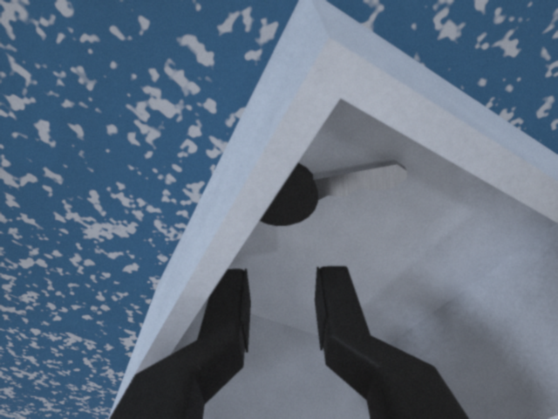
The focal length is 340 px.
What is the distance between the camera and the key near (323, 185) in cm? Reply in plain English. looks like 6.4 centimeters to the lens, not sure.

Measured from the camera, the key near (323, 185) is 10.9 cm away.

